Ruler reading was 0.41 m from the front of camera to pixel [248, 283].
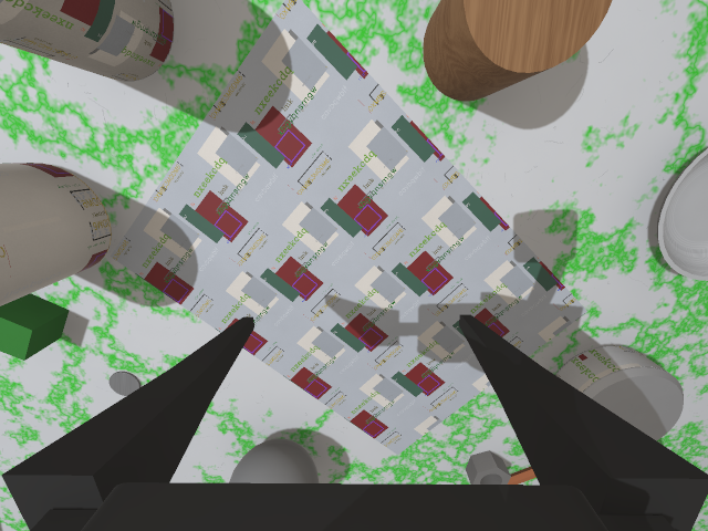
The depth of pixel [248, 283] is 0.41 m.
